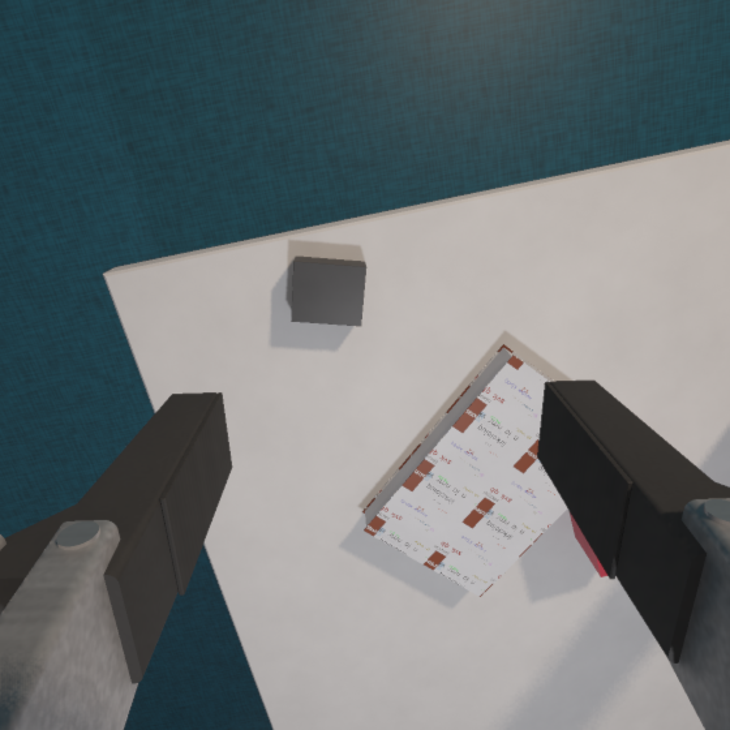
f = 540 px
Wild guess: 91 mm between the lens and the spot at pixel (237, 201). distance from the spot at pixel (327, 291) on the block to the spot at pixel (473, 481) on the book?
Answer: about 190 mm
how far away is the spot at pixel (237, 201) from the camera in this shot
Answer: about 1254 mm
